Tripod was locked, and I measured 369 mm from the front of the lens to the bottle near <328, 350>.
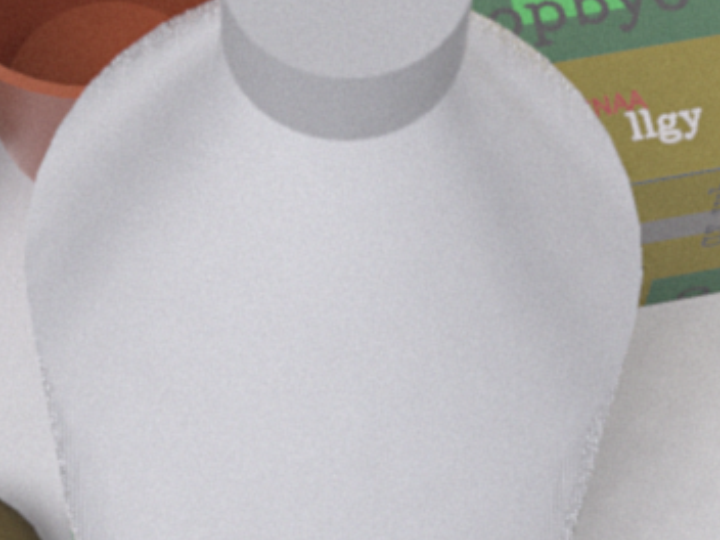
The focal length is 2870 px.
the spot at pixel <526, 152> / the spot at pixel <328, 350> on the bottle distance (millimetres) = 37
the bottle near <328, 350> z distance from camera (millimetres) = 369
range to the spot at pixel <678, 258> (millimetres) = 637
